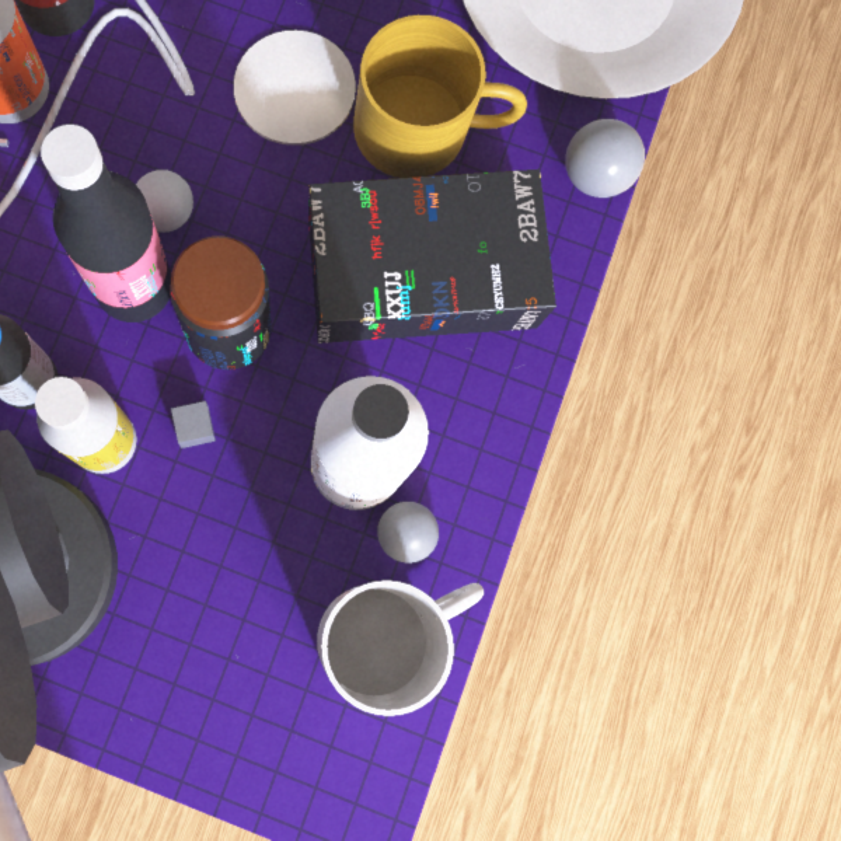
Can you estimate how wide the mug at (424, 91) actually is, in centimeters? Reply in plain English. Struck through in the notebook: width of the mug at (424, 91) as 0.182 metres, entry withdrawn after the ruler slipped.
Around 10.6 cm, I'd say.

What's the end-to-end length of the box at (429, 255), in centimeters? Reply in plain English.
Around 16.7 cm, longest side.

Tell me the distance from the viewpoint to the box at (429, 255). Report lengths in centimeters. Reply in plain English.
Looks like 72 cm.

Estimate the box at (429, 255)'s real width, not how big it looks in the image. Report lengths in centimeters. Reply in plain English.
The box at (429, 255): about 11.2 cm.

